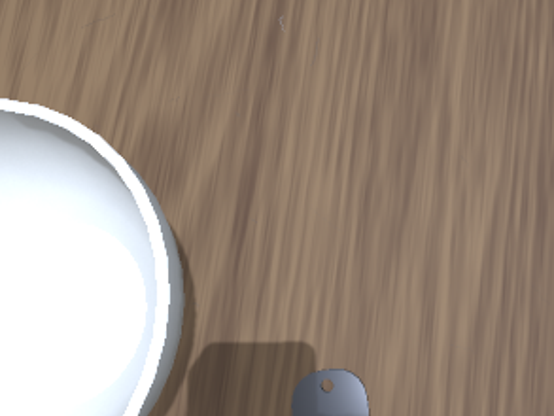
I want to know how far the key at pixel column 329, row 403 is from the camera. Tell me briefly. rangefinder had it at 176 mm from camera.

176 mm, going by the figure you gave.

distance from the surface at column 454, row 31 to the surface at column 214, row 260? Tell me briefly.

Straight line: 125 mm.

